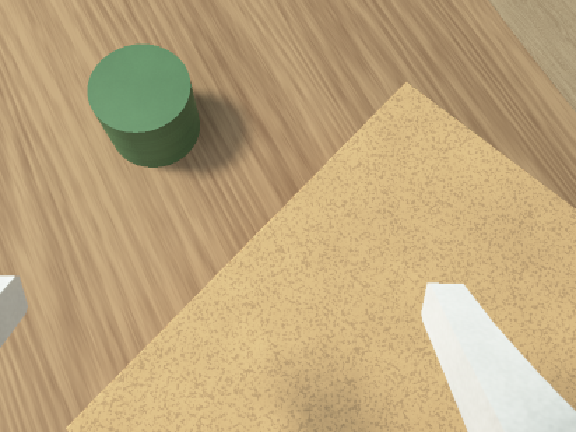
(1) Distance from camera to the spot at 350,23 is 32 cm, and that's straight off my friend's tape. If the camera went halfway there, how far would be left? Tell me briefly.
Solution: Going by the figure you gave, it's 16 cm.
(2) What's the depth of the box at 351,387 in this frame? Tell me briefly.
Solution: The camera is 18.6 cm from the box at 351,387.
